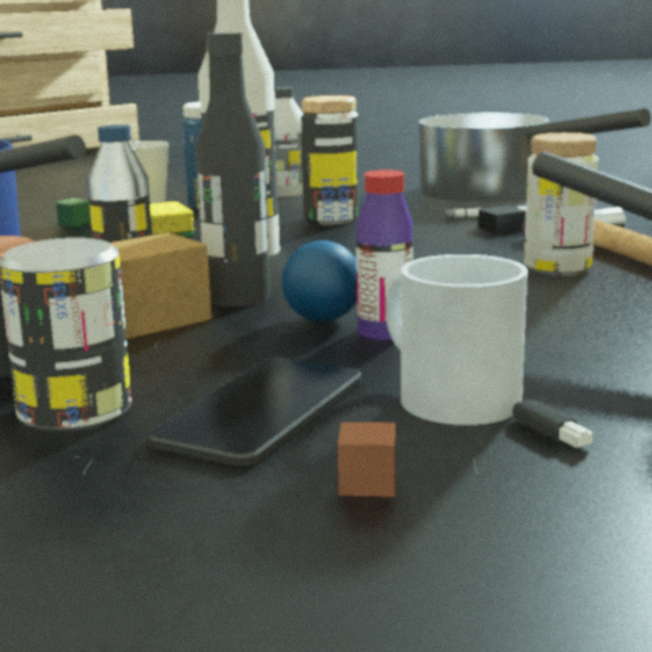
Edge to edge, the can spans 0.071 m.
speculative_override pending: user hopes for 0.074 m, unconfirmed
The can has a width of 0.071 m.
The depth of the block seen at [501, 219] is 1.133 m.
